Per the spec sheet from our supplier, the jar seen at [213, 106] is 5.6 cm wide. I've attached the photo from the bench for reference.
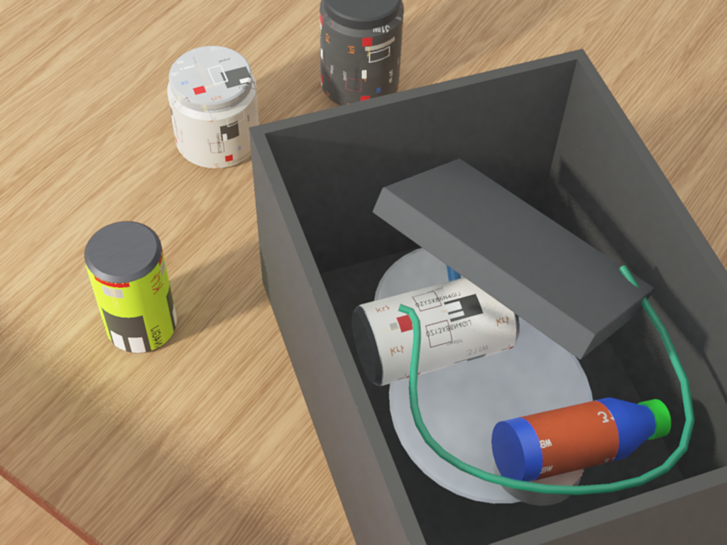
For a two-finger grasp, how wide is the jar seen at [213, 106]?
5.6 cm
